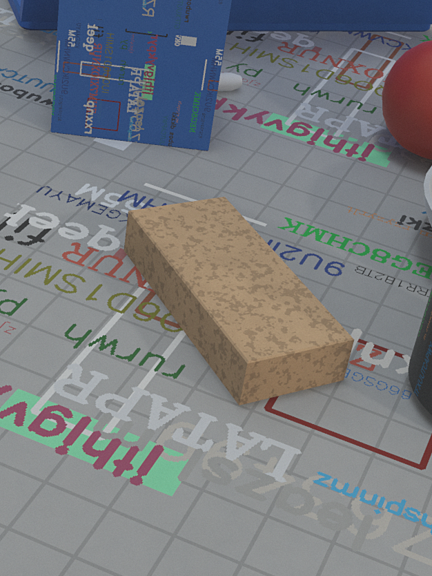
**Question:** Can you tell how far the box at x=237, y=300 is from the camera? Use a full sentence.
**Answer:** The camera sees the box at x=237, y=300 at a depth of 54.2 centimeters.

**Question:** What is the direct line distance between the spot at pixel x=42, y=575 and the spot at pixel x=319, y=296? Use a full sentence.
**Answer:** The straight-line distance between the spot at pixel x=42, y=575 and the spot at pixel x=319, y=296 is 23.3 centimeters.

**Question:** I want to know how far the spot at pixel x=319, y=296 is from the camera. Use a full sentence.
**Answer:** The camera sees the spot at pixel x=319, y=296 at a depth of 60 centimeters.

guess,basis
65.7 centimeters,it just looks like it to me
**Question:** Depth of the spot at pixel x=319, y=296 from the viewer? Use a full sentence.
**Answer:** The distance from the camera to the spot at pixel x=319, y=296 is 60 centimeters.

